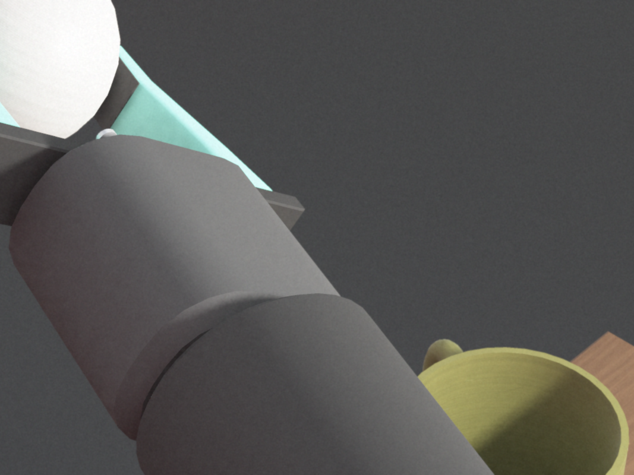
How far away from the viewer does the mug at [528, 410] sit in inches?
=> 33.8 inches
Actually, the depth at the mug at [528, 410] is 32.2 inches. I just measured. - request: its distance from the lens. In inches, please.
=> 32.2 inches
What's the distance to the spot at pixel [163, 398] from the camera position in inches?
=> 15.7 inches
